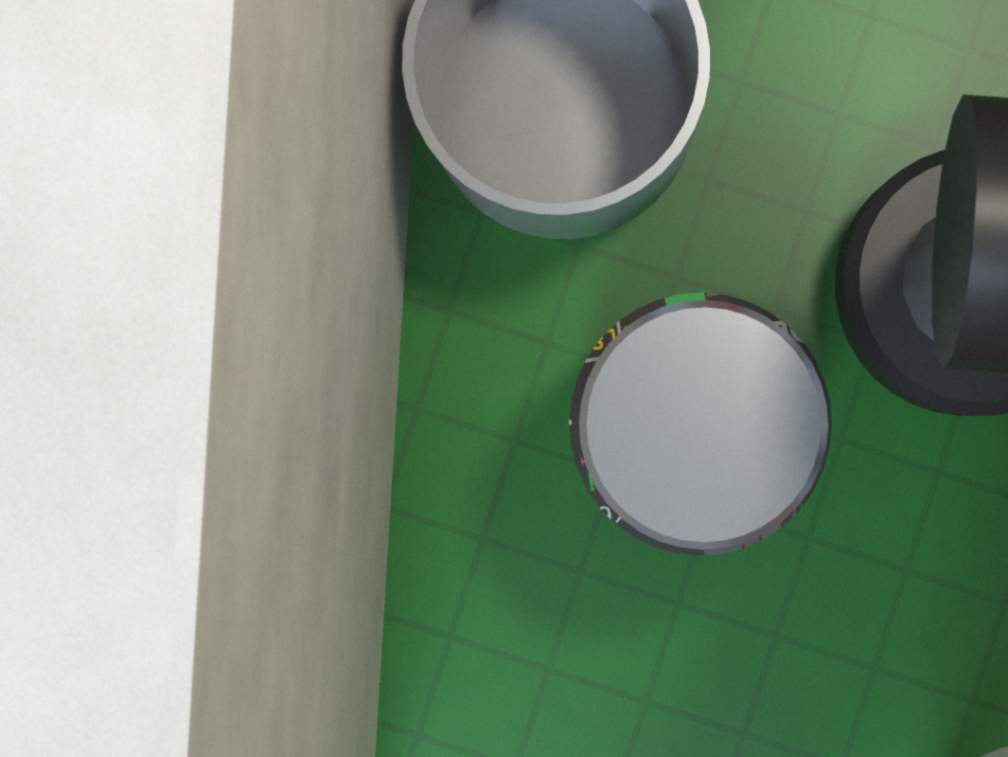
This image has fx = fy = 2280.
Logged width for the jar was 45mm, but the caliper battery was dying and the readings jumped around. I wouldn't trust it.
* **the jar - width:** 70mm
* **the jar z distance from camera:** 587mm
